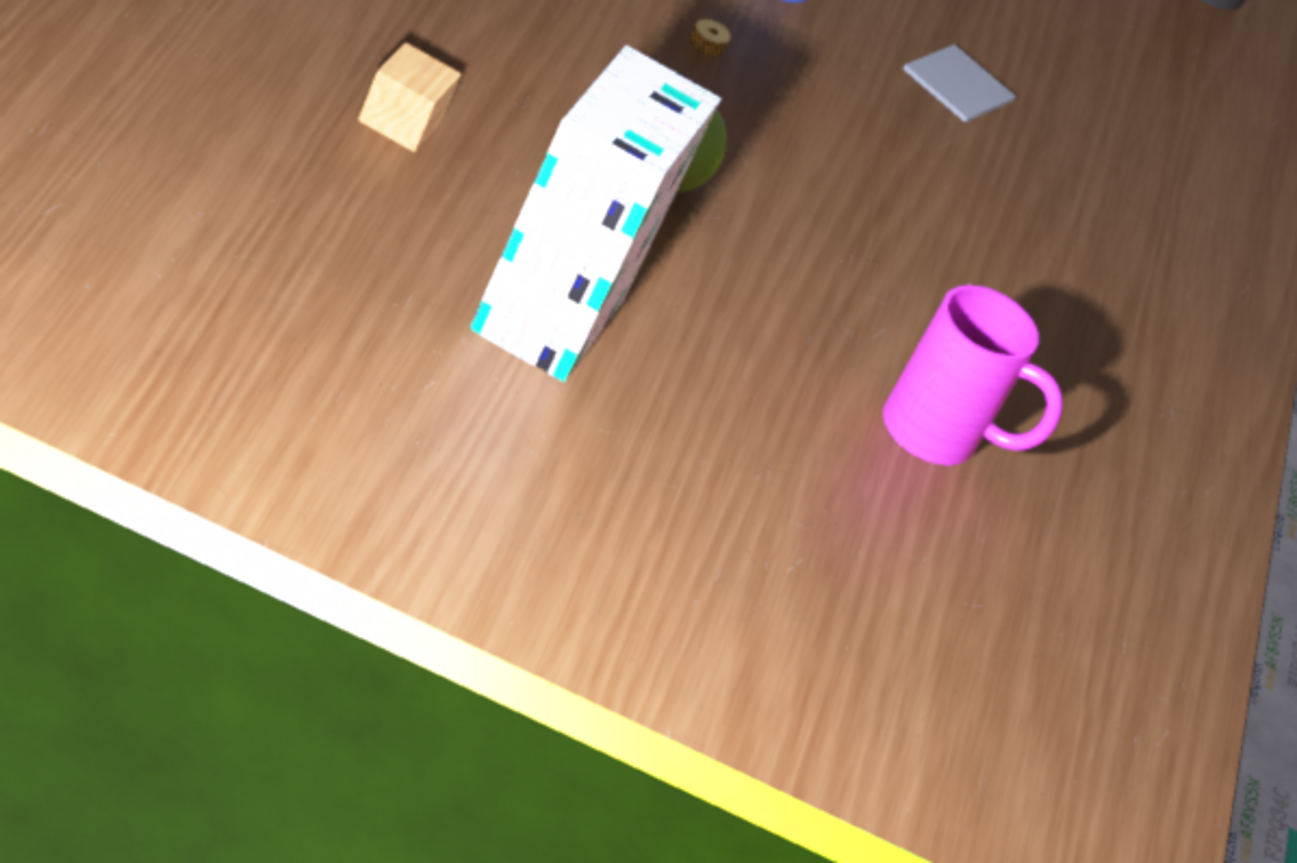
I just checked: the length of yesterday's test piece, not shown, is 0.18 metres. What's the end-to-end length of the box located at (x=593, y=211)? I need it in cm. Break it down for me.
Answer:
Depth ≈ 188.2 cm
Edge pixels: (523, 356), (662, 67)
Span in the image = √((662 - 523)² + (356 - 67)²) = 321 px
Focal length ≈ 3080 px
Actual span = depth · span in the image / focal length = 188.2 · 321 / 3080 = 19.6 cm
